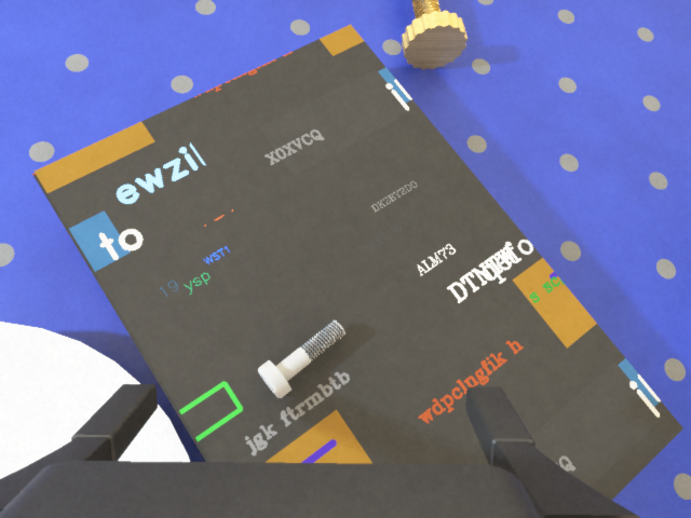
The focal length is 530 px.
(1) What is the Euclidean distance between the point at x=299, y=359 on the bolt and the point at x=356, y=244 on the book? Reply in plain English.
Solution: About 1.9in.
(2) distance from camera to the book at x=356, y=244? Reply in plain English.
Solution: Estimated at 7.3in.
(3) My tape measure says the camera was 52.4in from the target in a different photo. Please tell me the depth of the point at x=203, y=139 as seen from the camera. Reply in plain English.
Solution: Roughly 7.5in.
